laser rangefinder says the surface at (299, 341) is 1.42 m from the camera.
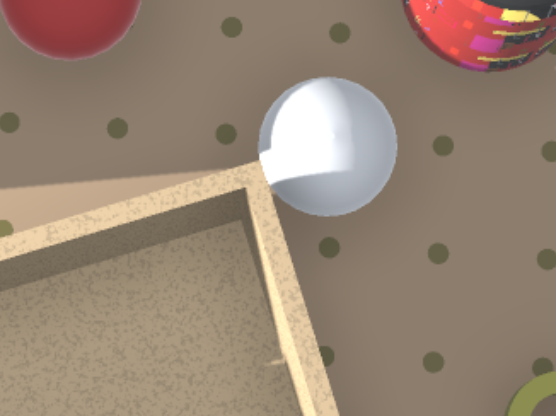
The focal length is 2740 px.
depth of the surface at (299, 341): 1.42 m.
